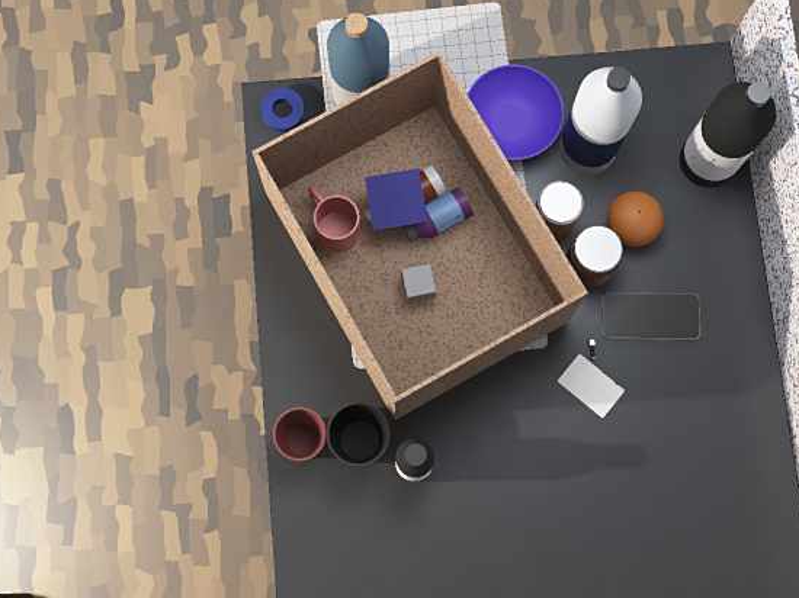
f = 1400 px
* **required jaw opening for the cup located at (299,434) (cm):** 8
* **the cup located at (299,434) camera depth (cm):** 206
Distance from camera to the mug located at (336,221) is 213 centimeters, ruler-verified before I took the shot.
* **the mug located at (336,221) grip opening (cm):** 7
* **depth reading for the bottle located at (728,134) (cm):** 192
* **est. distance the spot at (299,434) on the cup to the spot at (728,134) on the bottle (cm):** 75
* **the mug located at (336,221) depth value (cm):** 213
